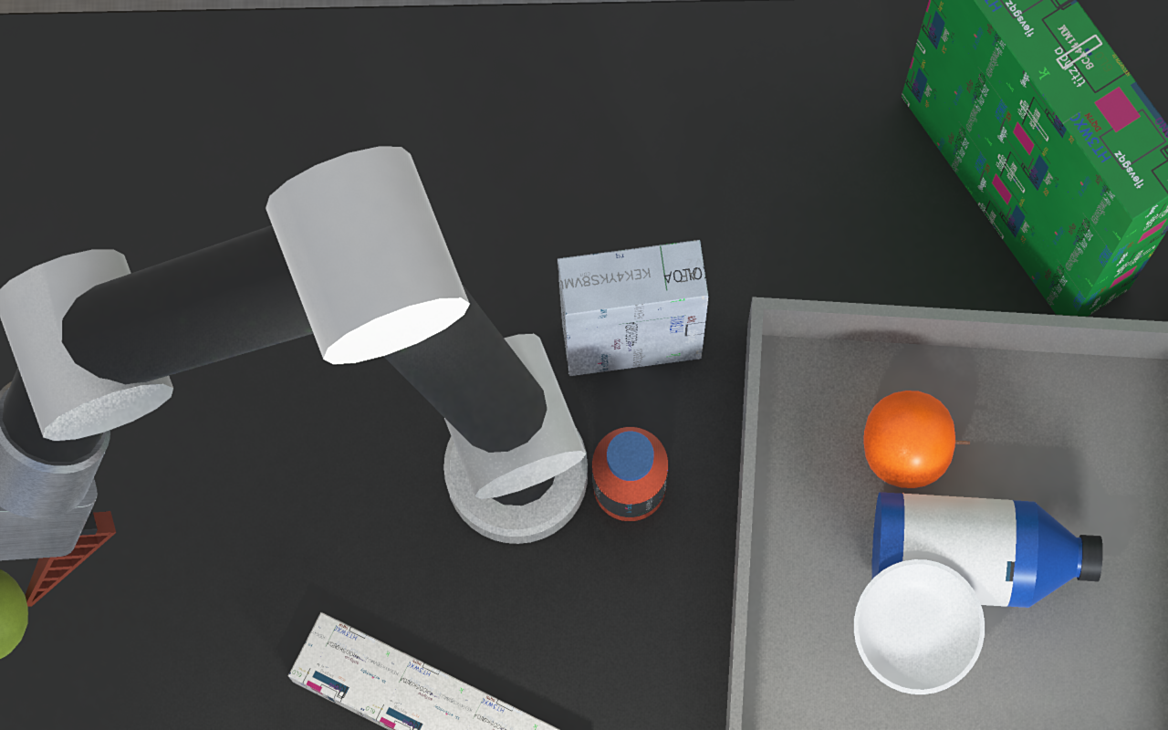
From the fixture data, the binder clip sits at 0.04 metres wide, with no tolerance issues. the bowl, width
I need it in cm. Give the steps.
Depth ~ 198.4 cm
Endpoints: (854, 626), (984, 626)
Apparent size = 984 - 854 = 130 px
Focal length ~ 3100 px
Physical size = depth * apparent size / focal length = 198.4 * 130 / 3100 = 8.3 cm
